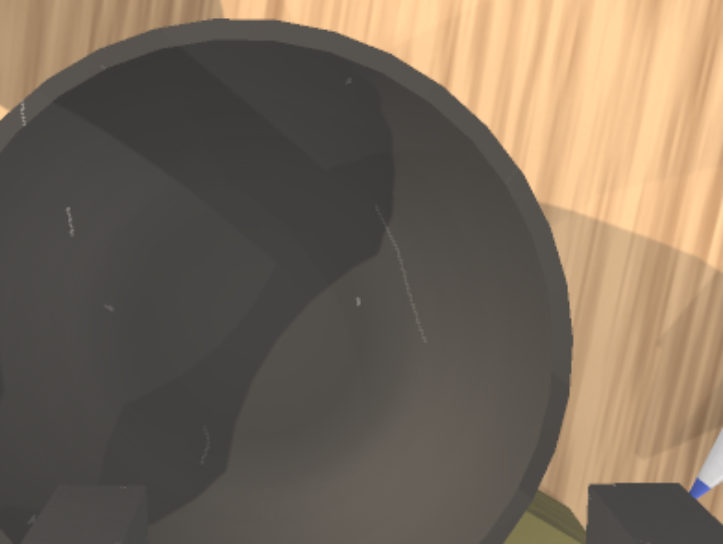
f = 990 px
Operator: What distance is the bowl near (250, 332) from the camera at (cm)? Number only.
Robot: 17.7
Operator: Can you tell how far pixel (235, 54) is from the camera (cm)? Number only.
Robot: 15.1
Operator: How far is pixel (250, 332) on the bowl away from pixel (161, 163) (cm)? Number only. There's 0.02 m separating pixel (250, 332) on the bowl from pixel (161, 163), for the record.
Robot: 2
